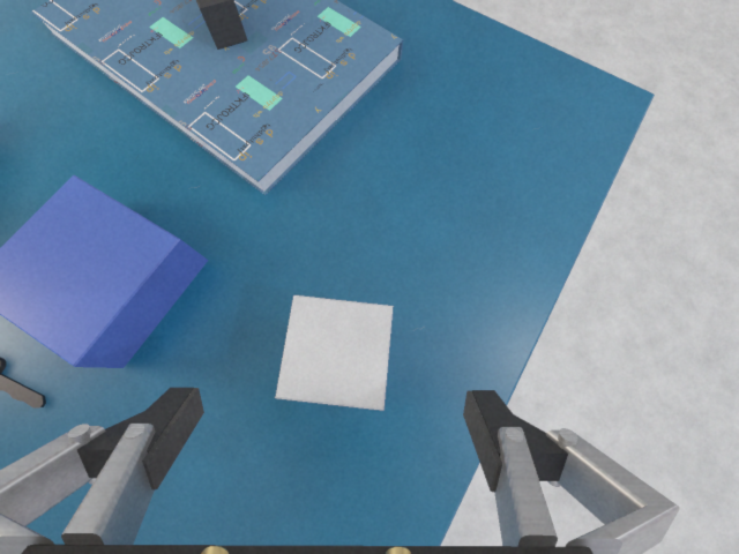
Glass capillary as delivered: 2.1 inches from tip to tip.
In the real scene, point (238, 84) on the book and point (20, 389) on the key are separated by 8.7 inches, point to point.
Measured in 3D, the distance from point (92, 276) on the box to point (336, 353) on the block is 5.2 inches.
